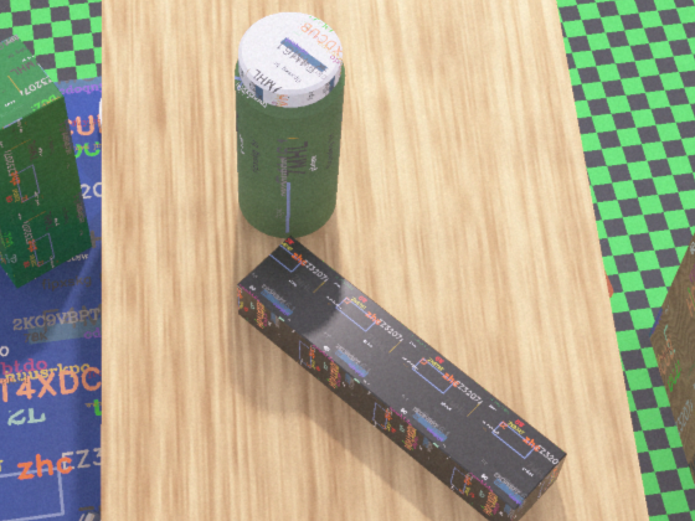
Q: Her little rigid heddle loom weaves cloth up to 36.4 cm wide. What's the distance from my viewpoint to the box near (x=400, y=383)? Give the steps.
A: Physical size ≈ 5.5 cm
Edge pixels: (366, 419), (427, 344)
Size in pixels = sqrt((427 - 366)^2 + (419 - 344)^2) = 97 px
Focal length ≈ 1580 px
Distance from the camera = focal length * physical size / size in pixels = 1580 * 5.5 / 97 = 89.6 cm
